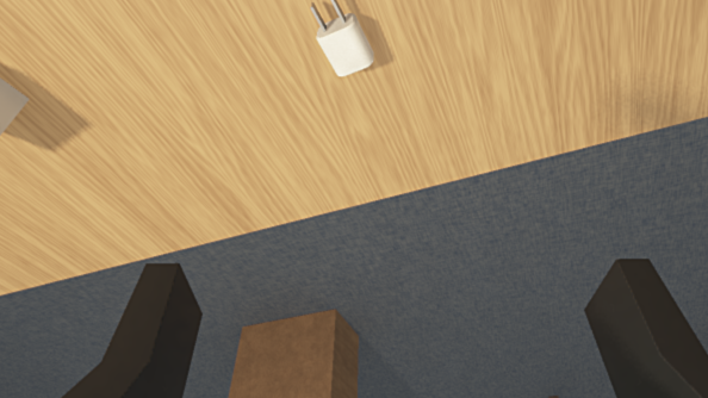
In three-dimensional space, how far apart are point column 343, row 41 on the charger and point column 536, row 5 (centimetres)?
around 11.5 cm
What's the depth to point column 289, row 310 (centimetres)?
around 184.6 cm
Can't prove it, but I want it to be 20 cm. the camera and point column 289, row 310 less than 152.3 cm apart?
no
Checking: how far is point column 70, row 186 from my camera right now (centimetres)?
around 41 cm
